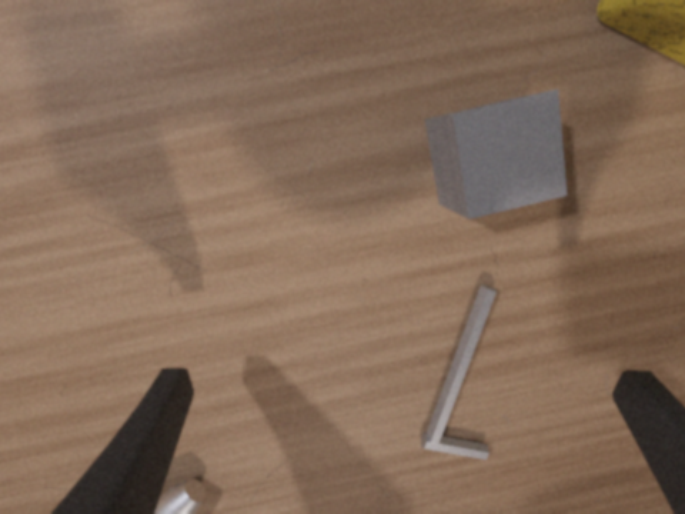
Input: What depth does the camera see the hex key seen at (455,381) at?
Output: 134 millimetres
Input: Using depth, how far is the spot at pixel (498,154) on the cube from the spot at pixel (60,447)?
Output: 154 millimetres
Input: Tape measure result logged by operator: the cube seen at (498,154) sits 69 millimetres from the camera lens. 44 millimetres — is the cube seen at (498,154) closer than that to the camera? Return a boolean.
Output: False
